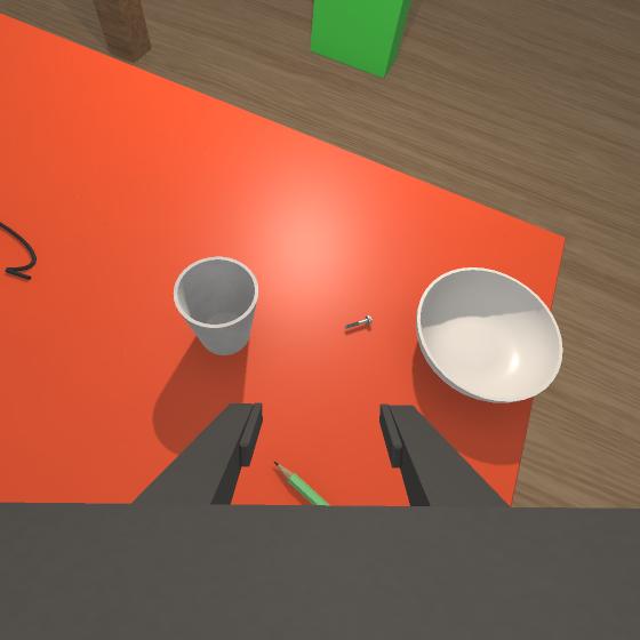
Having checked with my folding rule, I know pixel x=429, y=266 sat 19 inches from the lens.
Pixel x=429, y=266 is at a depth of 19 inches.
